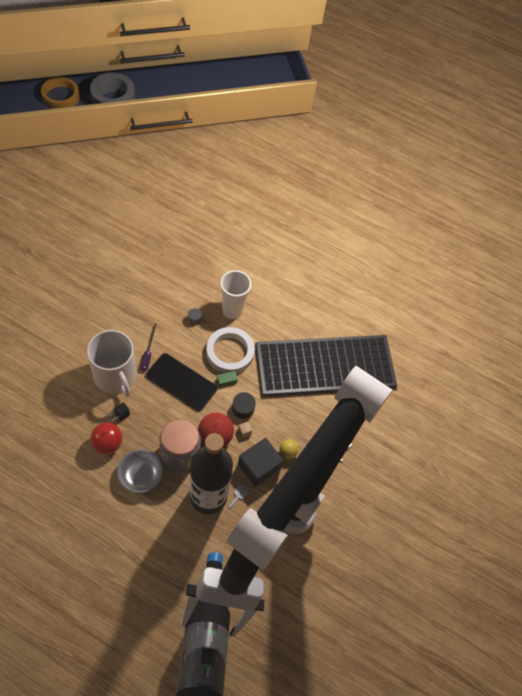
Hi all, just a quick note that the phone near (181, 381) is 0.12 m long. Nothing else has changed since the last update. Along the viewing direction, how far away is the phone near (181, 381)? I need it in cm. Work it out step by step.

Actual size ≈ 12.0 cm (given)
Opposite edges: (154, 363), (209, 399)
Size in the image = √((209 - 154)² + (399 - 363)²) = 66 px
Focal length ≈ 740 px
Distance from the camera = focal length · actual size / size in the image = 740 · 12.0 / 66 = 134.5 cm
